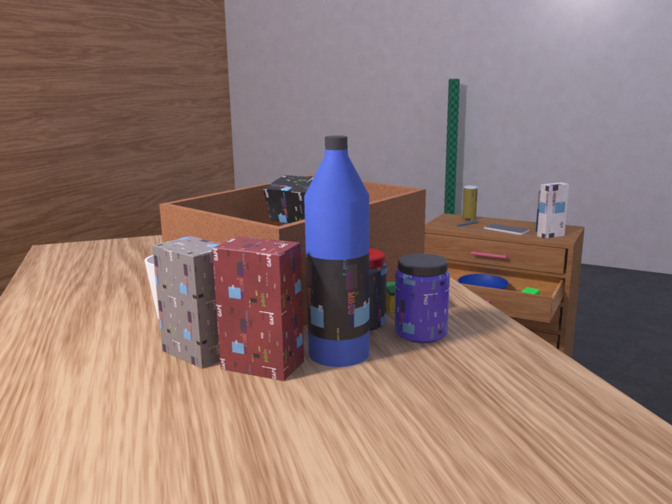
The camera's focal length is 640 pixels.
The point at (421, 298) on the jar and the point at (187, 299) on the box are 13.1 in apart.
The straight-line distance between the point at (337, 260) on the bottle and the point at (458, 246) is 60.9 in.
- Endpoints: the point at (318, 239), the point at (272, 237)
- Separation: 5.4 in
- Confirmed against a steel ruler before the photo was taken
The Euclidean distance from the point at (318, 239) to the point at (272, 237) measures 5.4 in.
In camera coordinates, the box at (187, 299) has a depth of 34.3 in.
